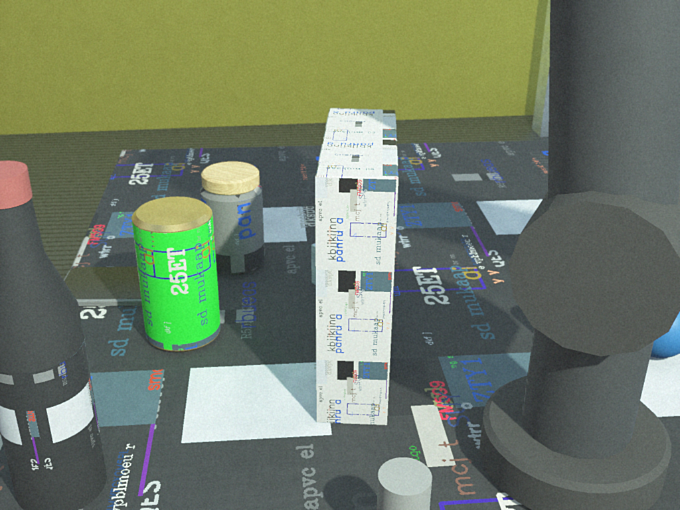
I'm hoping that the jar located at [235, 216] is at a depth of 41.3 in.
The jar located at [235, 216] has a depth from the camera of 30.6 in.
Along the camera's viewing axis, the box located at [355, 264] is 21.4 in out.
